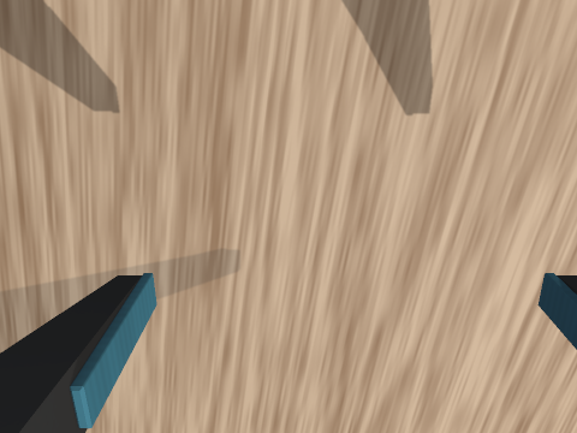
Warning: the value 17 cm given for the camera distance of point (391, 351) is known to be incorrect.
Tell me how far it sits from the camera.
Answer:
19 cm
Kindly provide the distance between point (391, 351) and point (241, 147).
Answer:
10 cm
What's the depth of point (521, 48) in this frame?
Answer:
14 cm
